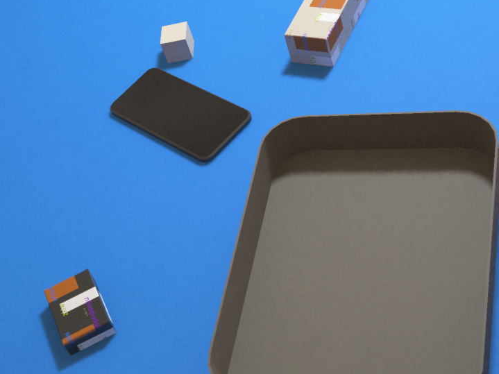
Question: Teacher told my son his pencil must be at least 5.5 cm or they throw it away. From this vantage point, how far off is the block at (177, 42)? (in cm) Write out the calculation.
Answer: Physical size: about 3.8 cm
Opposite edges: (161, 45), (193, 39)
Size in pixels = sqrt((193 - 161)^2 + (45 - 39)^2) = 33 px
Focal length: about 980 px
Depth = focal length * physical size / size in pixels = 980 * 3.8 / 33 = 112.8 cm
